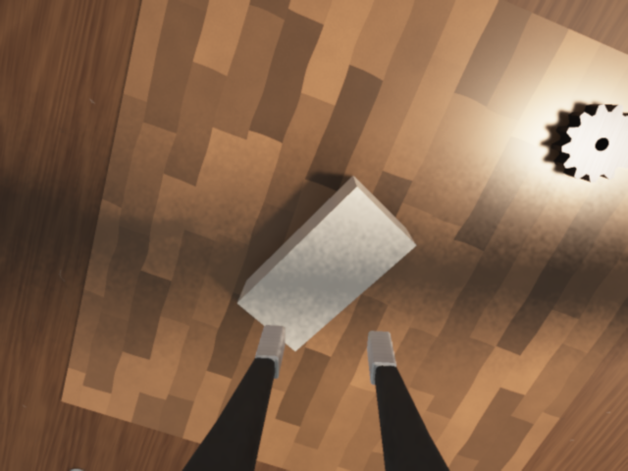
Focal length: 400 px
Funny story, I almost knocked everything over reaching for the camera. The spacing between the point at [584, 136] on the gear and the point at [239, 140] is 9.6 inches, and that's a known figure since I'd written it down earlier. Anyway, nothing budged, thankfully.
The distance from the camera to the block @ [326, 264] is 11.4 inches.
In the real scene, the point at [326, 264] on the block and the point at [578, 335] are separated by 9.3 inches, point to point.
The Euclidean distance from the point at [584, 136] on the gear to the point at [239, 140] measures 9.6 inches.
